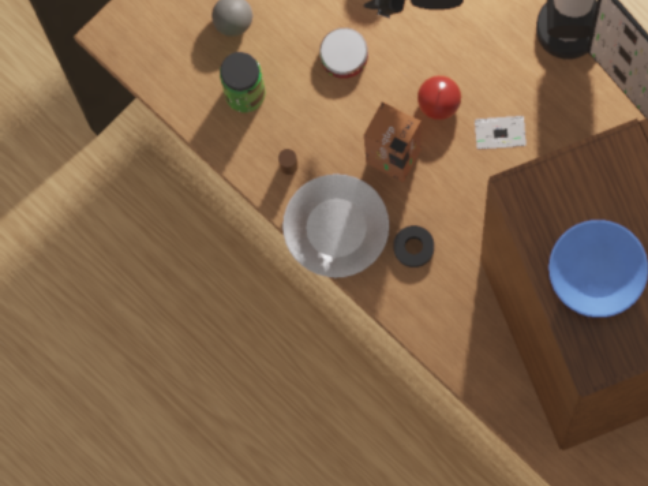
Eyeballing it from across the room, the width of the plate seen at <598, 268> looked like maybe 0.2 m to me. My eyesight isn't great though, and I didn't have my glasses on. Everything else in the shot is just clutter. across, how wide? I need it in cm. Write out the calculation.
Distance from the camera ≈ 404.7 cm
Endpoints: (550, 268), (647, 268)
Size in the image = 647 - 550 = 97 px
Focal length ≈ 2690 px
Actual size = distance from the camera * size in the image / focal length = 404.7 * 97 / 2690 = 14.6 cm
